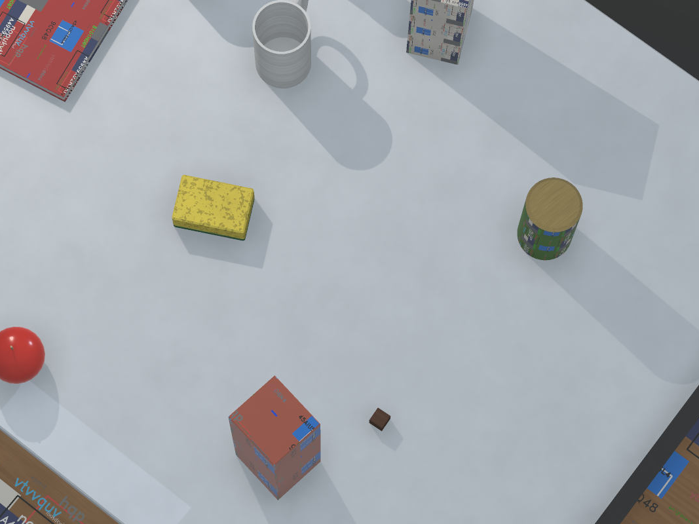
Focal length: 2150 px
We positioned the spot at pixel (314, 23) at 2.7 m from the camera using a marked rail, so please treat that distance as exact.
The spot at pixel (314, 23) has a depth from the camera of 2.7 m.
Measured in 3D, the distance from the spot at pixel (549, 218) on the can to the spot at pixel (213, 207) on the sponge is 0.41 m.
